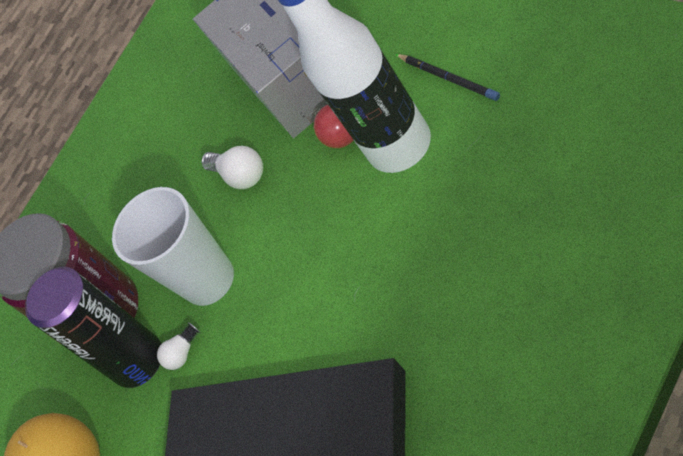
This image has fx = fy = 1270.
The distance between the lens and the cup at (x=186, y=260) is 1.04 m.
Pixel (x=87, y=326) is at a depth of 1 m.
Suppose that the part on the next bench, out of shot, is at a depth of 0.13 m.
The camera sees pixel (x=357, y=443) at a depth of 0.95 m.
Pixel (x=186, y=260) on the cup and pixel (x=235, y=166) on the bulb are 0.12 m apart.
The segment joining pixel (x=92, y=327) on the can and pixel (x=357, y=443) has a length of 0.23 m.
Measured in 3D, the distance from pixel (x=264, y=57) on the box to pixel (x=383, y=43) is 0.12 m.
